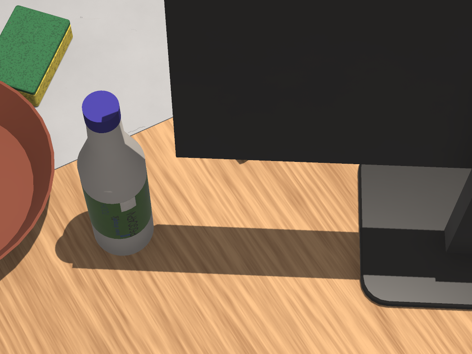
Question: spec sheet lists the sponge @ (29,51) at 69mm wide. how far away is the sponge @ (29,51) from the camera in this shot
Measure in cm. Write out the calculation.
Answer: Actual size = 6.9 cm (from the question)
Edges: (0, 35), (57, 66)
Size in the image = sqrt((57 - 0)^2 + (66 - 35)^2) = 65 px
Focal length ≈ 1050 px
Distance = focal length * actual size / size in the image = 1050 * 6.9 / 65 = 111.5 cm
